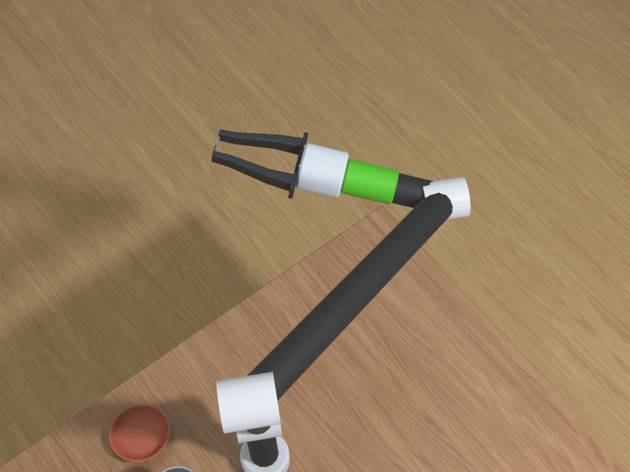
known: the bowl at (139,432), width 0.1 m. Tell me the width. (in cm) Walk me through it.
True size: about 10.0 cm (given)
No estimate is needed, so the answer is 10.0 cm.
